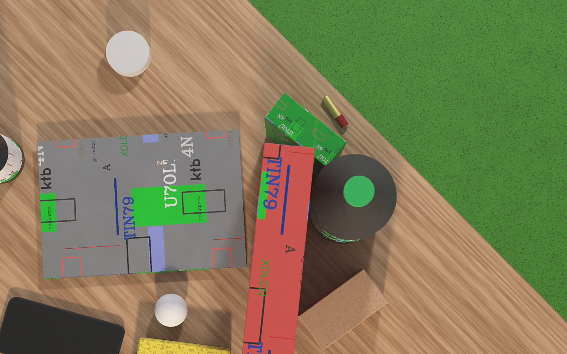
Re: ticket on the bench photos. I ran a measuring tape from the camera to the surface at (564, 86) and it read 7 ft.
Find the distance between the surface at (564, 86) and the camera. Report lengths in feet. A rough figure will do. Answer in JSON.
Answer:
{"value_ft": 7}
